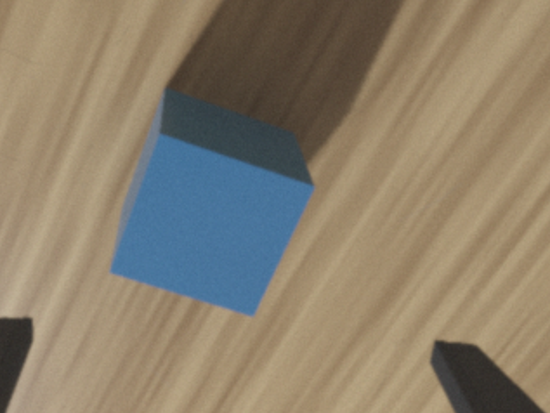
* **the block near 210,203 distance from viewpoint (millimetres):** 149
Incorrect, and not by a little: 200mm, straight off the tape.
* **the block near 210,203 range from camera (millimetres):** 200
